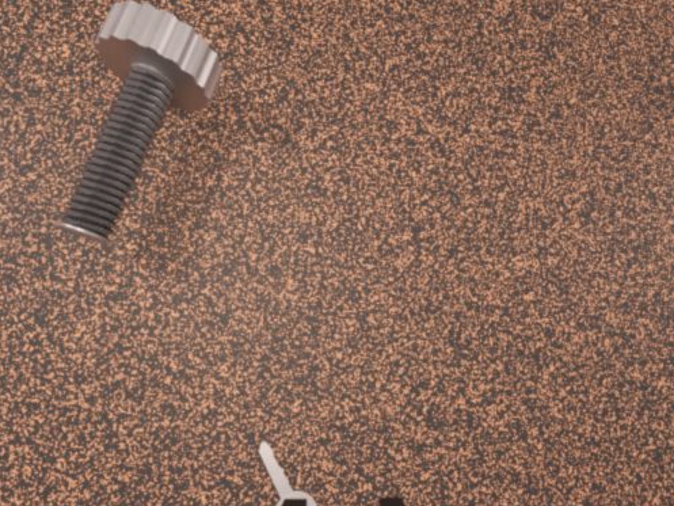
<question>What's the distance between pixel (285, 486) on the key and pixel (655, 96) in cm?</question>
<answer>approx. 29.2 centimeters</answer>
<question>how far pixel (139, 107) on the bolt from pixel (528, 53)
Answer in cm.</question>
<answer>approx. 20.7 centimeters</answer>
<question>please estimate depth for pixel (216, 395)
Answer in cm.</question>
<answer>approx. 19.9 centimeters</answer>
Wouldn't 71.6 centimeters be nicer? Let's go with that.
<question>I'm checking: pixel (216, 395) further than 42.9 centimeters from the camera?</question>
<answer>no</answer>
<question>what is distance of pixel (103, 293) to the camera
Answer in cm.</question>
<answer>approx. 20 centimeters</answer>
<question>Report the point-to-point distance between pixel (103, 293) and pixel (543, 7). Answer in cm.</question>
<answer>approx. 27.9 centimeters</answer>
